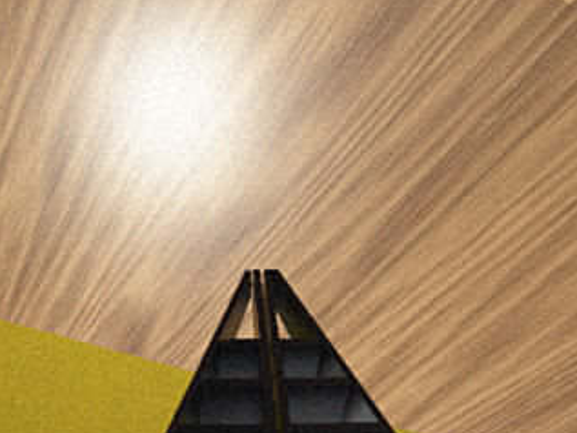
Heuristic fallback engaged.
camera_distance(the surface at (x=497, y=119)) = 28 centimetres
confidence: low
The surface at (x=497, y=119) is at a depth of 24.8 centimetres.
